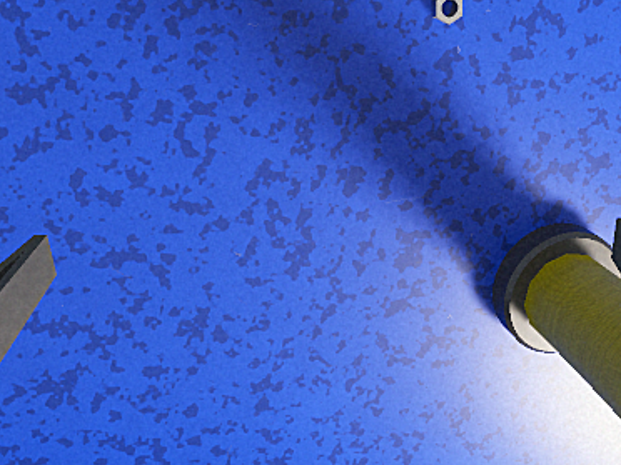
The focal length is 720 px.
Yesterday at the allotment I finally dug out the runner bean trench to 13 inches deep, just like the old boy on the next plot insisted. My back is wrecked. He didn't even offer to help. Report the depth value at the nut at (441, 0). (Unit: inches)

Around 15.6 inches.

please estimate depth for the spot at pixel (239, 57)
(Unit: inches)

The depth is 15.5 inches.

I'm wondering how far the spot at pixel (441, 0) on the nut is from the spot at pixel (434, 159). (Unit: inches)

Somewhere around 3.8 inches.

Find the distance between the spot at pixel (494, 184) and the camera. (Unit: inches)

About 18 inches.

